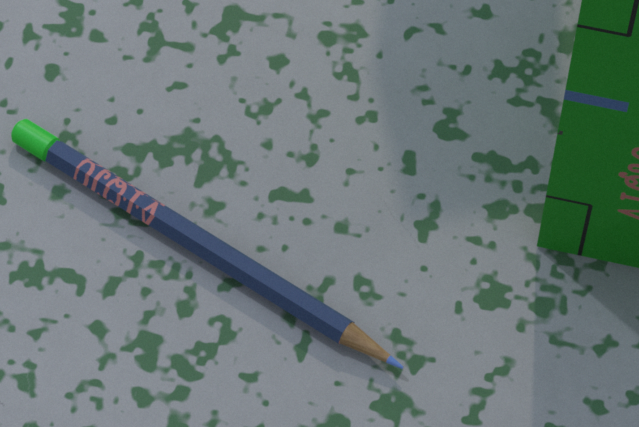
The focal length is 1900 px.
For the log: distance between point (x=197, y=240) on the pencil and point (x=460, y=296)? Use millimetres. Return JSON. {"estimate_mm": 75}
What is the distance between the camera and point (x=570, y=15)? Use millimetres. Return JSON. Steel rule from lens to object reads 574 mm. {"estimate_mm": 574}
